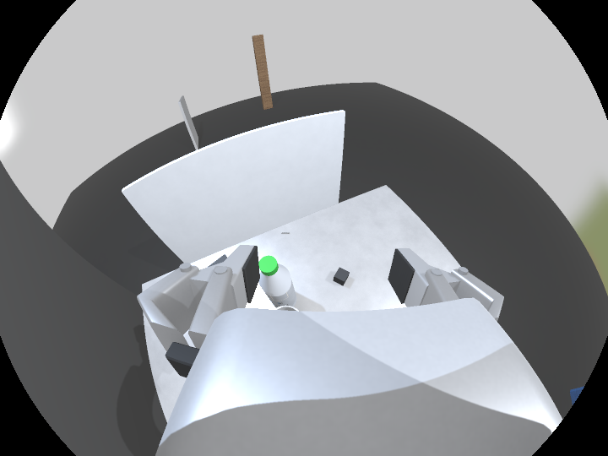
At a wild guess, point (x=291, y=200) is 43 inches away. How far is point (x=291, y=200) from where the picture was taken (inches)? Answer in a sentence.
The scene depth at point (x=291, y=200) is 38.1 inches.

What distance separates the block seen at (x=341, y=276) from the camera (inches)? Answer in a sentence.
The distance from the camera to the block seen at (x=341, y=276) is 17.7 inches.

